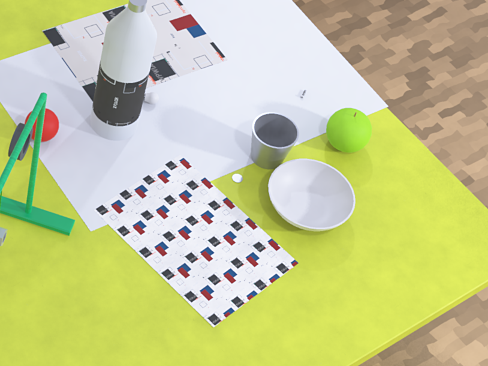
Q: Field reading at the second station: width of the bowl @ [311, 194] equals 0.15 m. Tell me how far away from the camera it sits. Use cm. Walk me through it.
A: Real size = 15.0 cm (as stated)
Edges: (269, 195), (354, 195)
Size in pixels = 354 - 269 = 85 px
Focal length: about 1320 px
Distance = focal length * real size / size in pixels = 1320 * 15.0 / 85 = 232.9 cm
